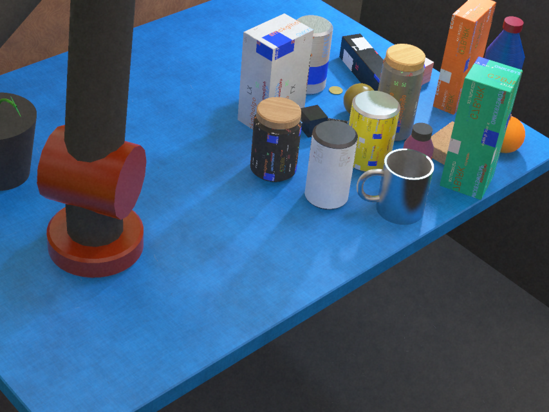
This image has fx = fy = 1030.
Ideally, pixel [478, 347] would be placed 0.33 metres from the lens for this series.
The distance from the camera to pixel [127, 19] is 1.23 metres.
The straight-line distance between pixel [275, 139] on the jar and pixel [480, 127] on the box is 0.3 metres.
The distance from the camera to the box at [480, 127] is 1.51 metres.
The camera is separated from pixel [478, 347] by 2.18 metres.
